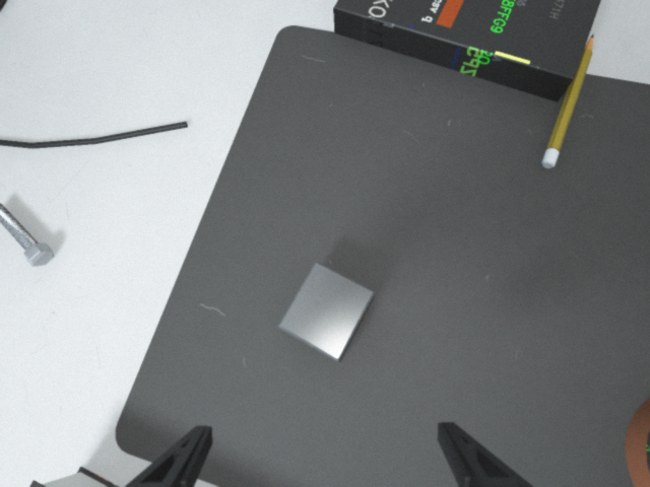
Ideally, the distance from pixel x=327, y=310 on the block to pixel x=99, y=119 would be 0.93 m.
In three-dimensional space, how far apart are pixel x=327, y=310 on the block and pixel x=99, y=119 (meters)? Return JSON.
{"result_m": 0.212}
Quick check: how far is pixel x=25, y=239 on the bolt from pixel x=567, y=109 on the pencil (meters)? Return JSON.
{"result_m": 0.337}
